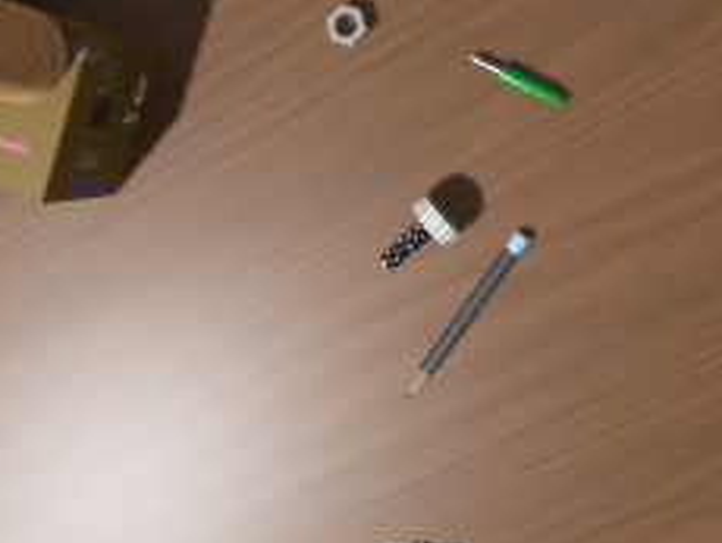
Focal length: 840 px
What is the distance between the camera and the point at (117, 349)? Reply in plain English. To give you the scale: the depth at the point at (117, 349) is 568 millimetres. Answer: The camera sees the point at (117, 349) at a depth of 568 millimetres.
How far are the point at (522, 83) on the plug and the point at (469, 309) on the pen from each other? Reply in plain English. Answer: A string stretched from the point at (522, 83) on the plug to the point at (469, 309) on the pen would measure 139 millimetres.
